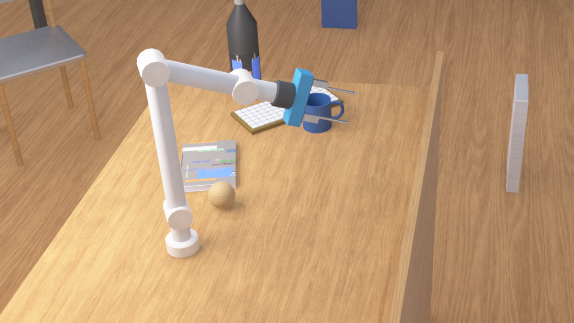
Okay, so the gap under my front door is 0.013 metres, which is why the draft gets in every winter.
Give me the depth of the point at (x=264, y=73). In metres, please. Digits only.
4.71
